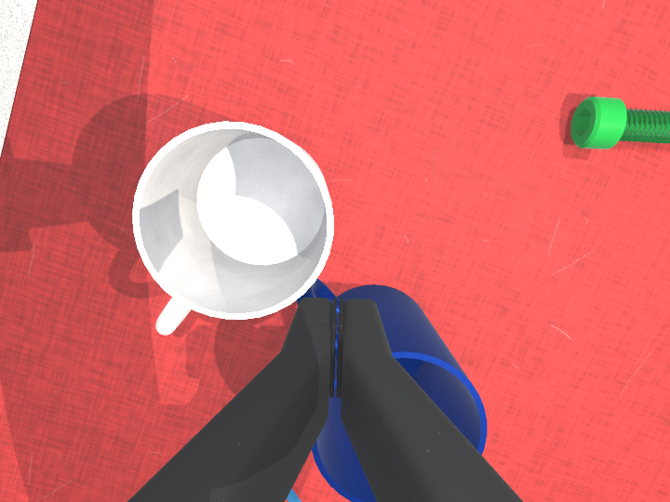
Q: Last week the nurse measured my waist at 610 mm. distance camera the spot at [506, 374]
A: About 339 mm.
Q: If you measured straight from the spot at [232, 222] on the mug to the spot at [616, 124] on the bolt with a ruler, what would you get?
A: 243 mm or so.
